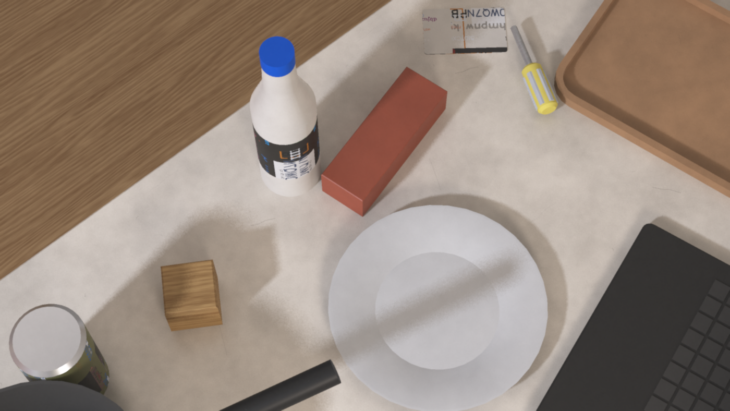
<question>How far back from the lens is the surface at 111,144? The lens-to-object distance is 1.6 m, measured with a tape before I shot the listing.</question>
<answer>1.6 m, as you mentioned.</answer>
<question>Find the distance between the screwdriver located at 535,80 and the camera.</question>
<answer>1.02 m from the camera.</answer>
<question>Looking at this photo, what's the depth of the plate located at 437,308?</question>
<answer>The camera is 0.97 m from the plate located at 437,308.</answer>
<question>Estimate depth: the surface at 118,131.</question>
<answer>Depth: 1.61 m.</answer>
